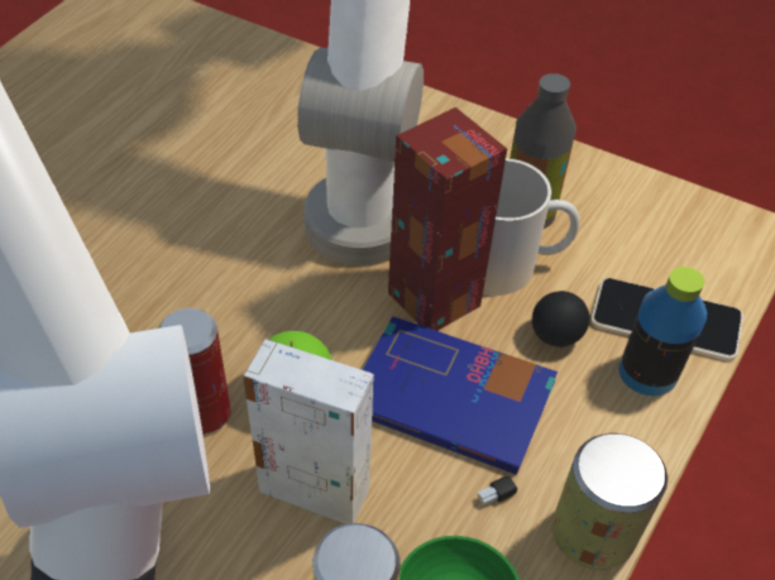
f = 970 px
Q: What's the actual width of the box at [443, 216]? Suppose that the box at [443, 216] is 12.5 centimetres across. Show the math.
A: Real span = 12.5 cm (as stated)
Answer: 12.5 cm
